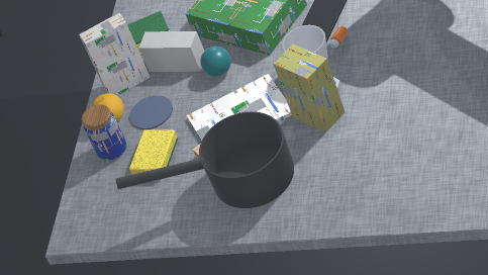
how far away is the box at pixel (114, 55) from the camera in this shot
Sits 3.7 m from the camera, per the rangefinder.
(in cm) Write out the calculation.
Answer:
Depth ≈ 370.0 cm (given)
So the depth is 370.0 cm.
